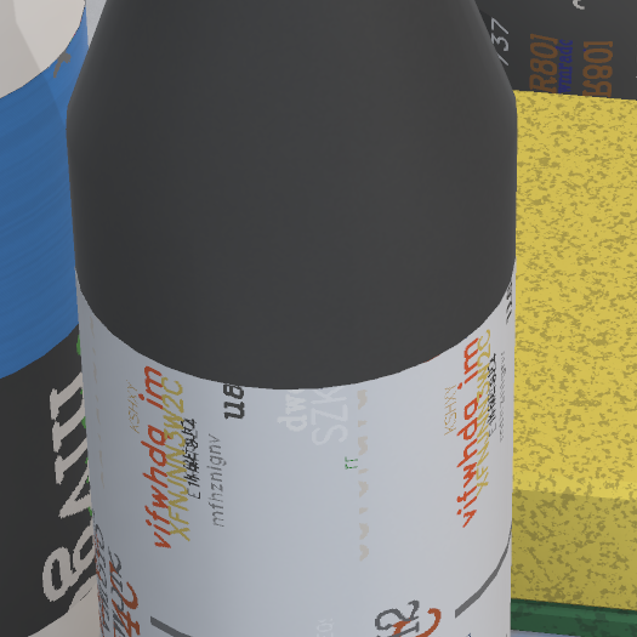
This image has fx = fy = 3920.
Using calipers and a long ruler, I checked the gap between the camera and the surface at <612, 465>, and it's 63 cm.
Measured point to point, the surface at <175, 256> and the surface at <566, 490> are 13.9 cm apart.
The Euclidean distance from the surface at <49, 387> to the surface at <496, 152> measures 11.5 cm.
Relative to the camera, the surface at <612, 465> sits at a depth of 63 cm.
